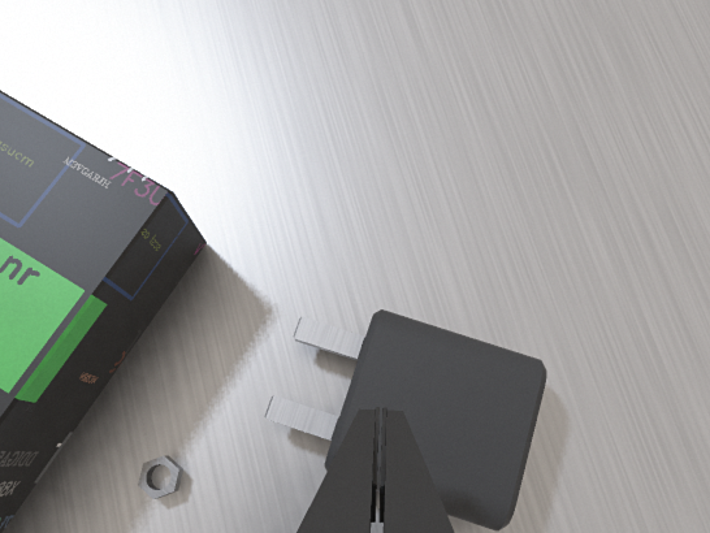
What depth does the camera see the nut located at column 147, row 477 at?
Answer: About 174 millimeters
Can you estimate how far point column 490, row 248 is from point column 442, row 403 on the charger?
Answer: About 55 millimeters
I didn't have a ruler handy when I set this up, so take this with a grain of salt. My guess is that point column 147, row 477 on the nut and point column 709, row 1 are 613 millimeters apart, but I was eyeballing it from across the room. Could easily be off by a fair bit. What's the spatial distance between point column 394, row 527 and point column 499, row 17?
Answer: About 176 millimeters
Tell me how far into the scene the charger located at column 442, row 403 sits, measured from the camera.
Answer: About 163 millimeters
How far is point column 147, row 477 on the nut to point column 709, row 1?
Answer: About 232 millimeters
